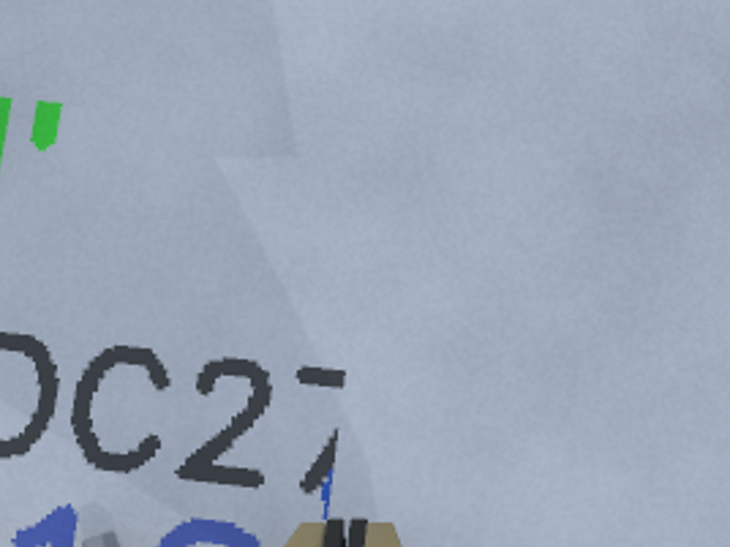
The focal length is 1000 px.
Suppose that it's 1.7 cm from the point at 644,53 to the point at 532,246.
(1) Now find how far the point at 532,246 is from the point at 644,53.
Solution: 1.7 cm.
